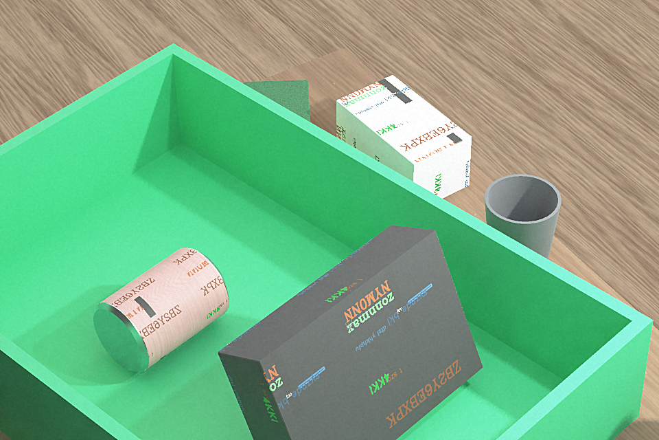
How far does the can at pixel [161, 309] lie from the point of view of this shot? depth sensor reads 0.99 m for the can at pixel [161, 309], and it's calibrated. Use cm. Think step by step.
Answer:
Depth = 99.0 cm (your figure)
So the depth is 99.0 cm.
